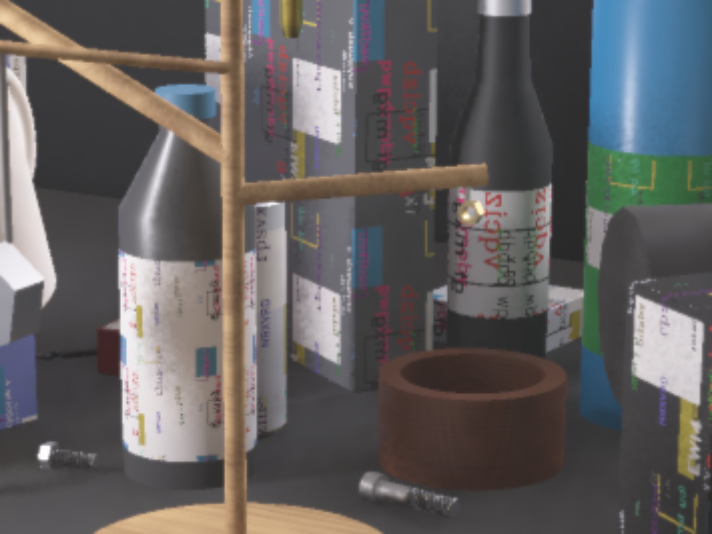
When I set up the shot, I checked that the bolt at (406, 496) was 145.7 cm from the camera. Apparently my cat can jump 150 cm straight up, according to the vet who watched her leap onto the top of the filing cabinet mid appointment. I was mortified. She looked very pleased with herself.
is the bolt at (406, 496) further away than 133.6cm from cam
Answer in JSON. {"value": true}
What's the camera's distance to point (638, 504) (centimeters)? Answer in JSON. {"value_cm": 120.1}
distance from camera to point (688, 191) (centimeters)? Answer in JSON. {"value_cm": 158.4}
